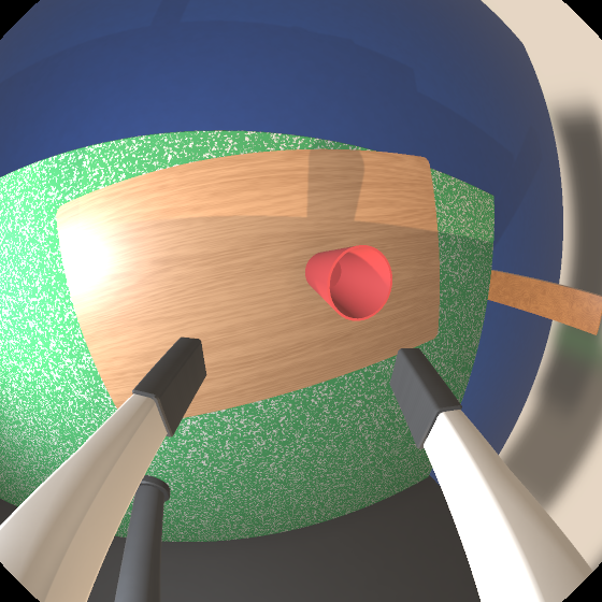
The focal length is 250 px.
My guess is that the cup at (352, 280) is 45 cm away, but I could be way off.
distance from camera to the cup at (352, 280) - 35.6 cm.
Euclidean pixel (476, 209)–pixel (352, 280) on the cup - 40.9 cm.
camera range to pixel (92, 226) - 25.4 cm.
